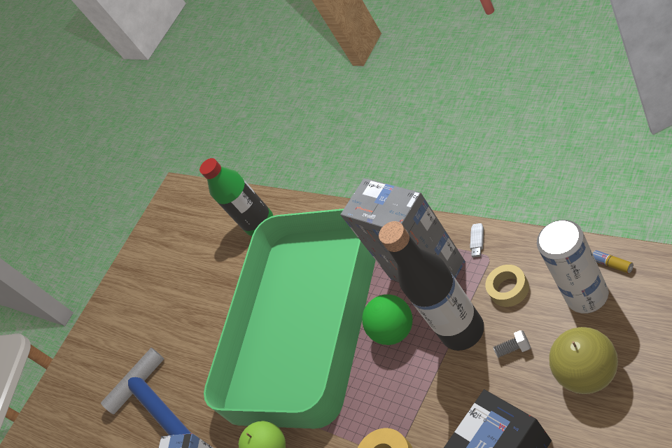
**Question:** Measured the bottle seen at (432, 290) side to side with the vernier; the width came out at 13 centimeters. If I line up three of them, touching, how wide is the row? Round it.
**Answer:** 39 centimeters

